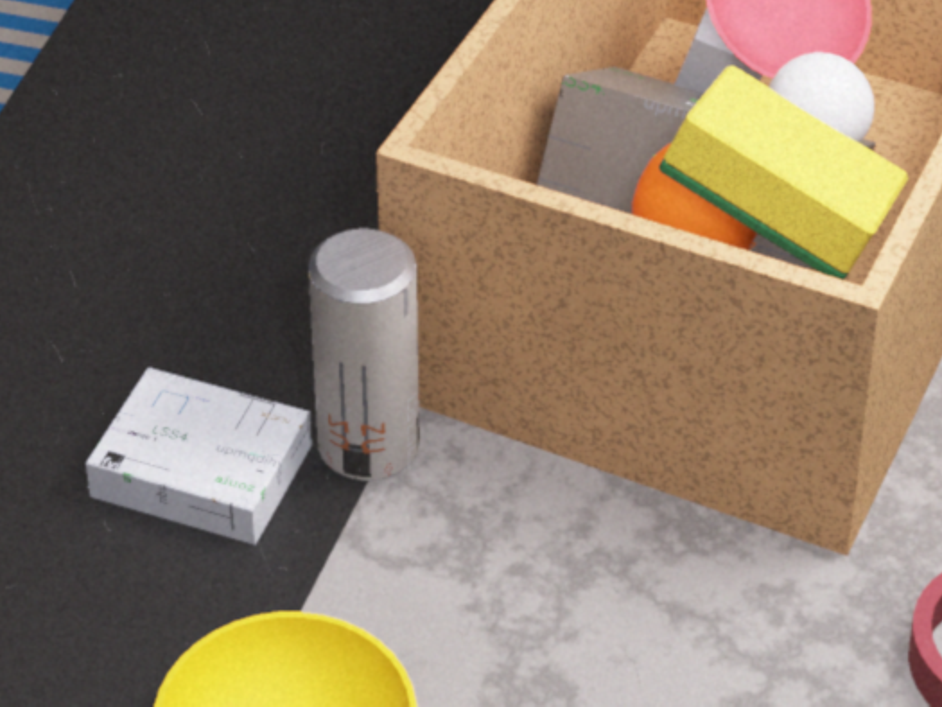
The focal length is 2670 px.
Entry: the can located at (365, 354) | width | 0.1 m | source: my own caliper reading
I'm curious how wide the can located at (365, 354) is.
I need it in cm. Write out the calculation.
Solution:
True span ≈ 10.0 cm, as given
There's nothing to calculate: the width is 10.0 cm.
